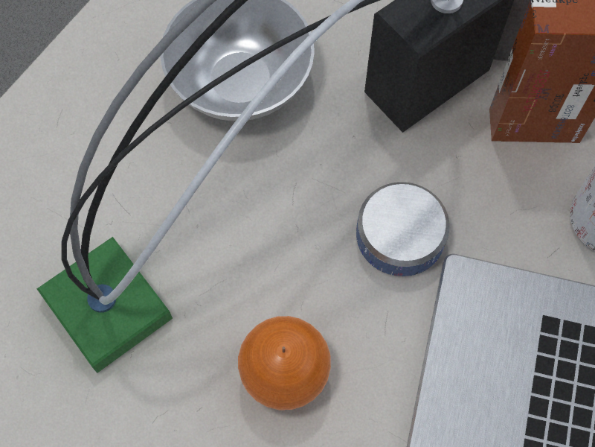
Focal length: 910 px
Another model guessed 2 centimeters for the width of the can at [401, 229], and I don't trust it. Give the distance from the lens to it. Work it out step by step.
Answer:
Physical span ≈ 8.5 cm
Endpoints: (356, 229), (448, 229)
Apparent span = 448 - 356 = 92 px
Depth = focal length * physical span / apparent span = 910 * 8.5 / 92 = 84.1 cm
